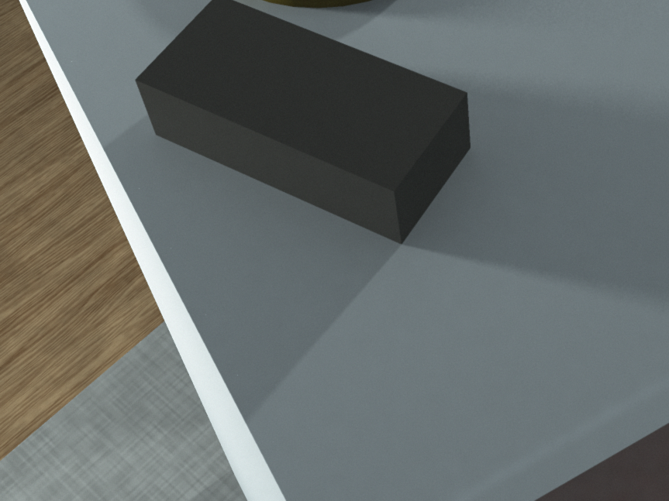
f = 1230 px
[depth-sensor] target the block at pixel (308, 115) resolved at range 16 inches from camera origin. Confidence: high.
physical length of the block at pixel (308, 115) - 4 inches
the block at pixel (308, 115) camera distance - 16 inches
